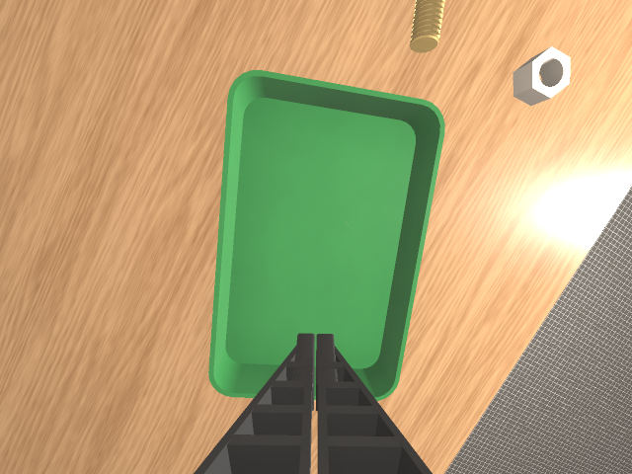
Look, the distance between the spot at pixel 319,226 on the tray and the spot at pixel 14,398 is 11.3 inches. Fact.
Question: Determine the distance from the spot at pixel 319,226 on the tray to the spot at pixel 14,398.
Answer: The answer is 11.3 inches.

